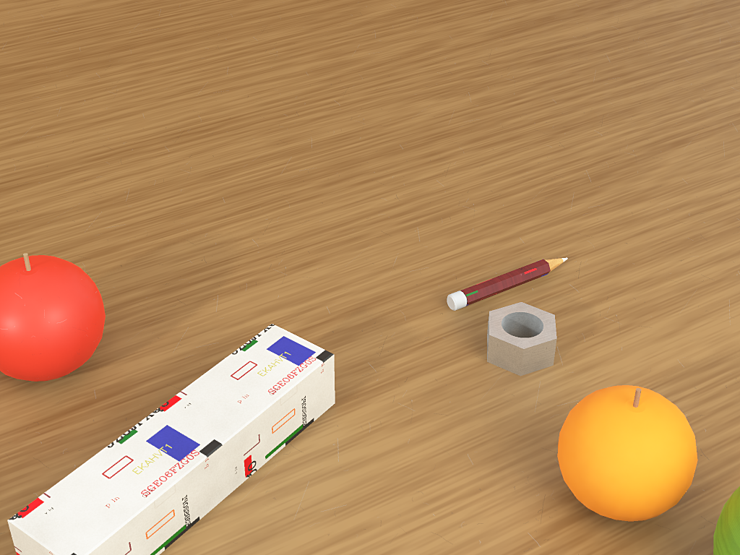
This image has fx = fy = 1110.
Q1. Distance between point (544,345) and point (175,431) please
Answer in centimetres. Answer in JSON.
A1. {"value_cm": 21.6}

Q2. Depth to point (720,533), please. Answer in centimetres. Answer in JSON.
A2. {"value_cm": 48.5}

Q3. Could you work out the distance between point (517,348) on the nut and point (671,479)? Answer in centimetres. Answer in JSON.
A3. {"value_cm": 13.7}

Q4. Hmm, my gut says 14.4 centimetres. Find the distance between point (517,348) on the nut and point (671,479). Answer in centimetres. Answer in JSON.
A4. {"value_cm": 13.7}

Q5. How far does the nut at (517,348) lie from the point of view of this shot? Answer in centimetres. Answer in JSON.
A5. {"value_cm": 63}

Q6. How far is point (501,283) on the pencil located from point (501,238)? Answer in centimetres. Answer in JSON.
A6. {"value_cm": 6.4}

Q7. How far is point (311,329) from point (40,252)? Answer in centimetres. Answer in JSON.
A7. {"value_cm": 20.1}

